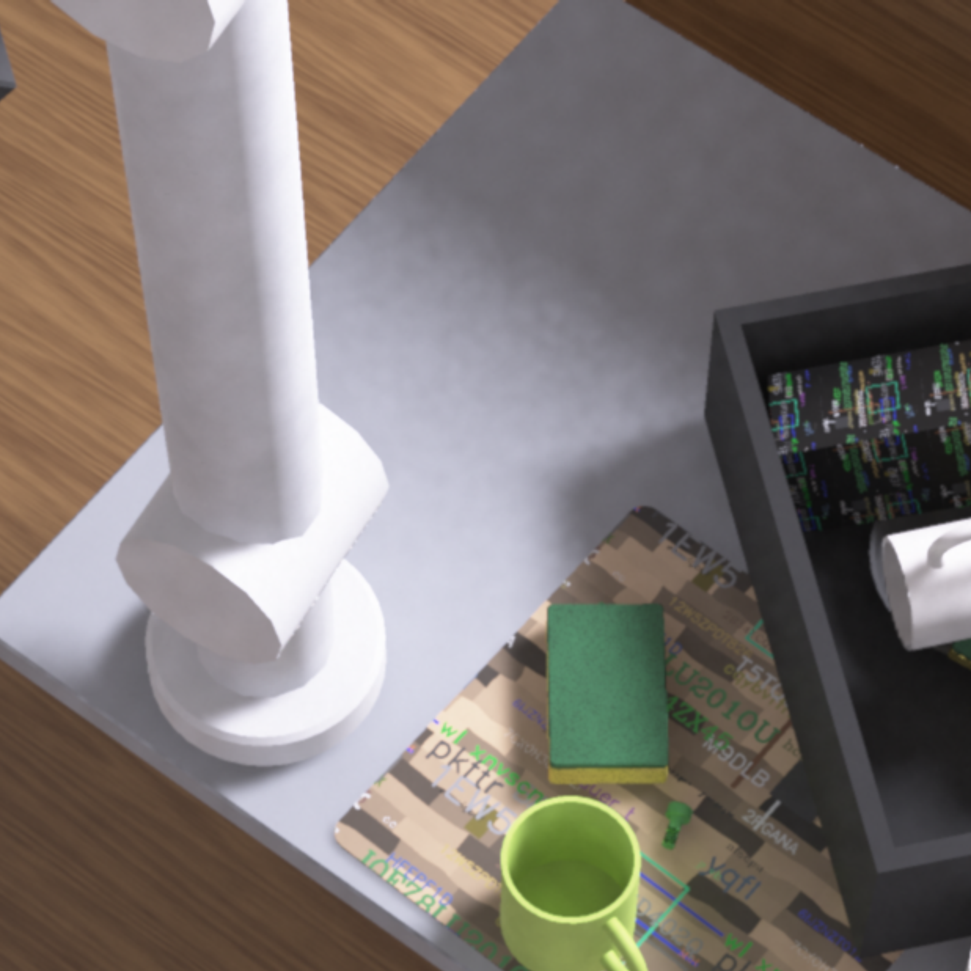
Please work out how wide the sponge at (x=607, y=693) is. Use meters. 0.07
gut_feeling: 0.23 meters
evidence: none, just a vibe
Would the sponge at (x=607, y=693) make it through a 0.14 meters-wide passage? yes
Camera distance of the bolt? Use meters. 2.25
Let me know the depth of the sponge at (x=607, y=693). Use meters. 2.27
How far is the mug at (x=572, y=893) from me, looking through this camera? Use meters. 2.24
